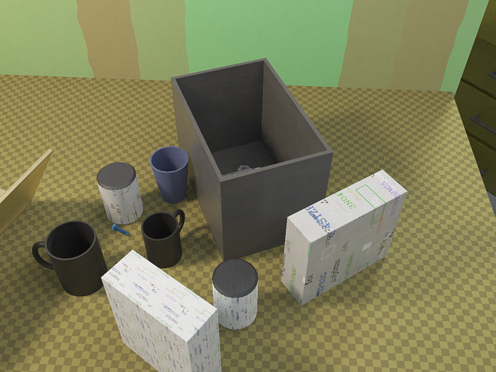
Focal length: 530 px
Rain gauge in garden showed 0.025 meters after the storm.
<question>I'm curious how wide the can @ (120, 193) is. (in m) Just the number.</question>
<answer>0.071</answer>
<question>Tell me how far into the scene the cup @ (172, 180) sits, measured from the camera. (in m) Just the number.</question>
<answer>1.038</answer>
